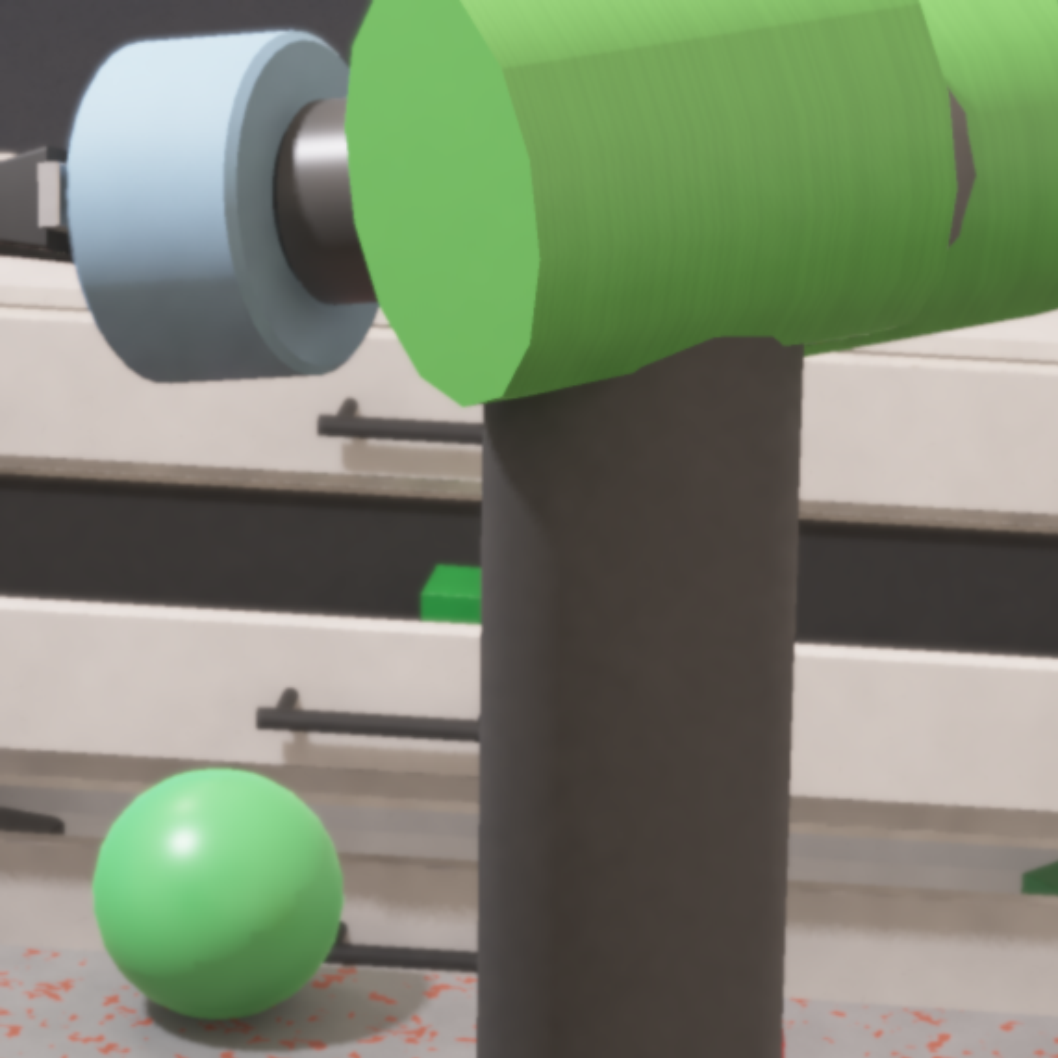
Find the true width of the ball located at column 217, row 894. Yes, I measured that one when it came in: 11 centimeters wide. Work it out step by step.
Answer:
Physical span ≈ 11.0 cm (as stated)
There's nothing to calculate: the width is 11.0 cm.
